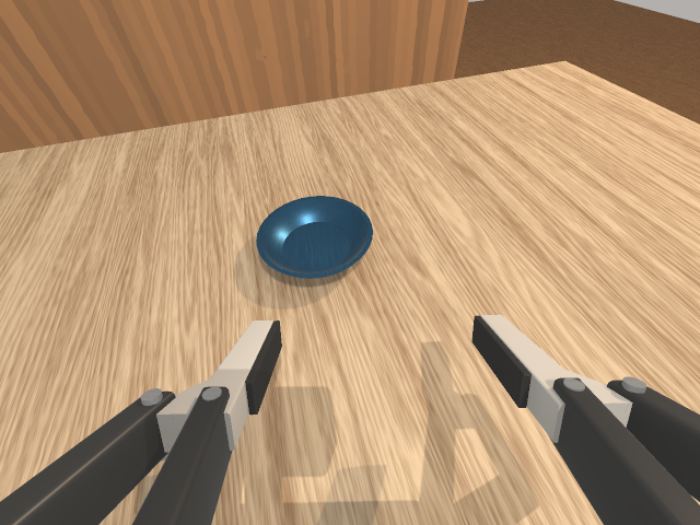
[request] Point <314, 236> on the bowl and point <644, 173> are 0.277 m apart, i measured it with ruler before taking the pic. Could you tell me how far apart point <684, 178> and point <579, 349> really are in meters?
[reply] Approx. 0.207 m
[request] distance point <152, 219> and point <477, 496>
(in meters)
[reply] Approx. 0.271 m
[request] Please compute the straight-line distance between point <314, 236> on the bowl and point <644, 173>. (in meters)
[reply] 0.277 m
